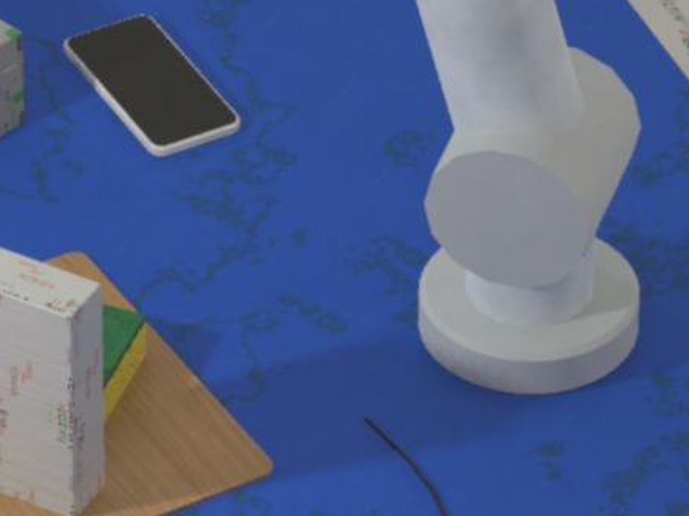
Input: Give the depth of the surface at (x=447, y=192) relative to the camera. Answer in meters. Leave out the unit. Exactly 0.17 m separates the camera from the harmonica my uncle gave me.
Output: 4.67
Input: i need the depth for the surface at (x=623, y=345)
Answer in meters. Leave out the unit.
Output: 4.75
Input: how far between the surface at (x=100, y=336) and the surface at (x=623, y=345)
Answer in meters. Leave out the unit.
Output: 0.37
